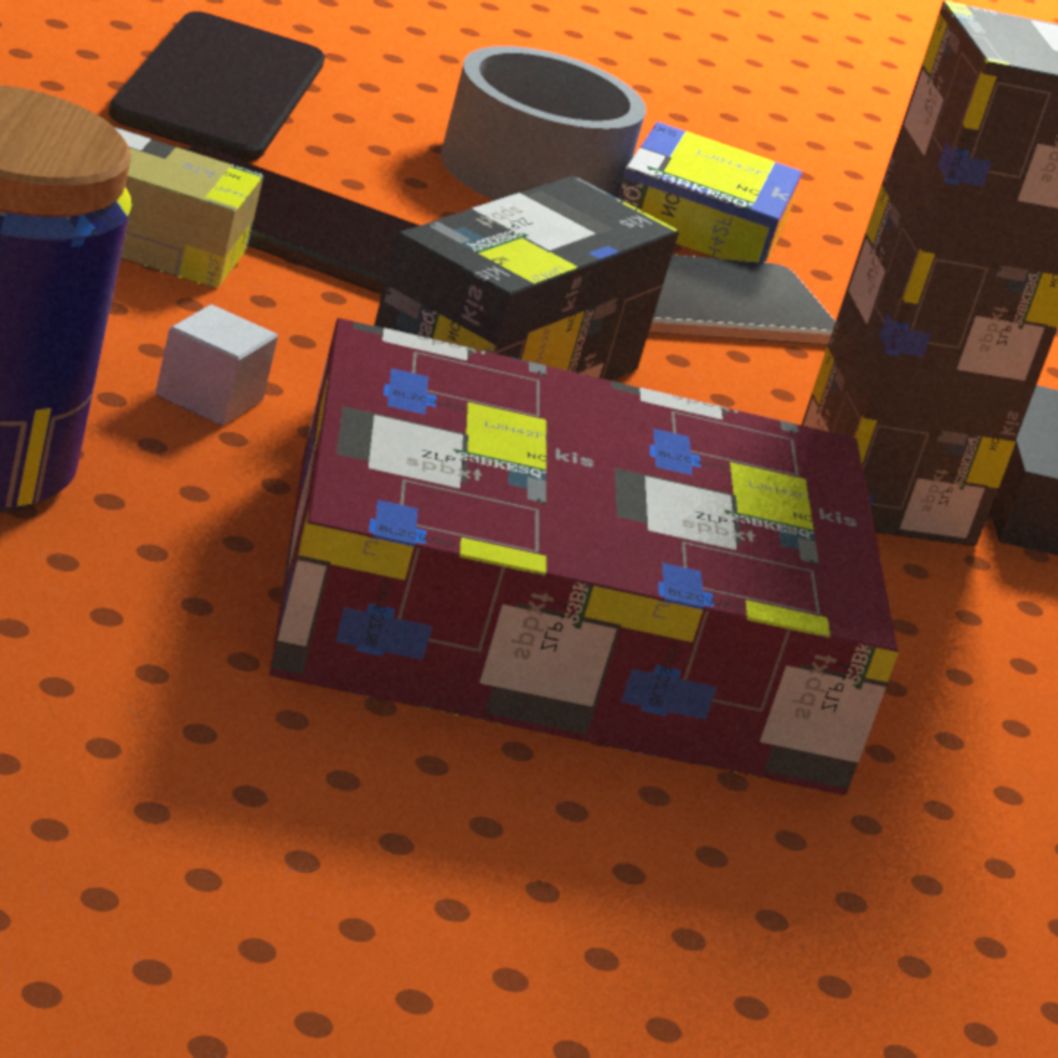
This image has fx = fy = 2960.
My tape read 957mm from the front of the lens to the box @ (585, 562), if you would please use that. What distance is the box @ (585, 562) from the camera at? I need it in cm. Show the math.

Depth ≈ 95.7 cm (given)
There's nothing to calculate: the depth is 95.7 cm.
